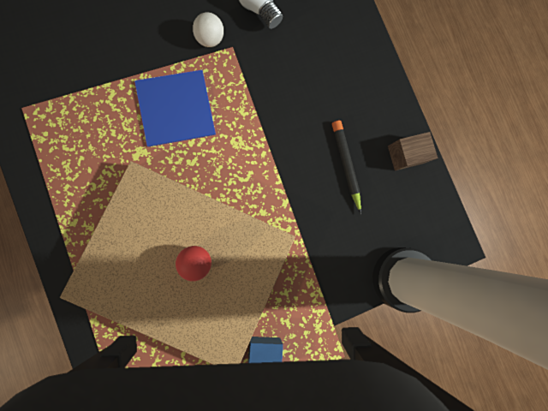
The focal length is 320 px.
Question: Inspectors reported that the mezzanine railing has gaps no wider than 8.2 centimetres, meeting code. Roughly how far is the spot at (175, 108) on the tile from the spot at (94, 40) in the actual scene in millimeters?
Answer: The vector from the spot at (175, 108) on the tile to the spot at (94, 40) has a length of 154 millimeters.

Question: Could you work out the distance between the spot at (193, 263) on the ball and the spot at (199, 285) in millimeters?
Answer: From the spot at (193, 263) on the ball to the spot at (199, 285) it is 53 millimeters.

